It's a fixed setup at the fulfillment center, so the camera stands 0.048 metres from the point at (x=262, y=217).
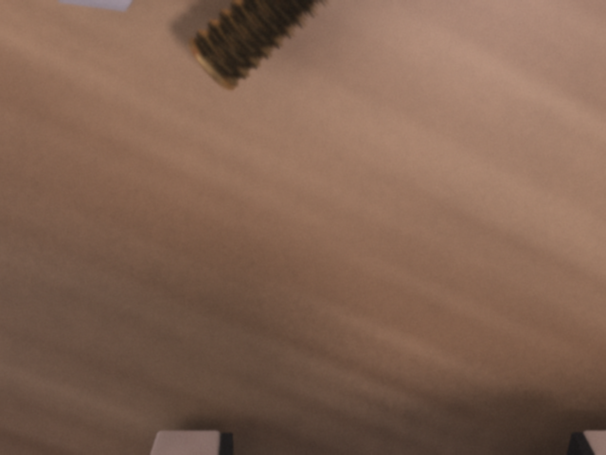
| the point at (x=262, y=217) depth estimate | 0.048 metres |
